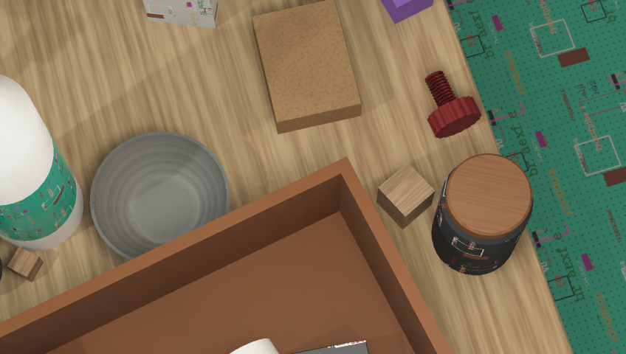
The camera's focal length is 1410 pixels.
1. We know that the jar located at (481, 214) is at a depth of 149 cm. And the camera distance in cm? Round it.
I'll go with the given 149 cm.
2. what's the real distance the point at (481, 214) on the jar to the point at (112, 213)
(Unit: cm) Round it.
I get 44 cm.
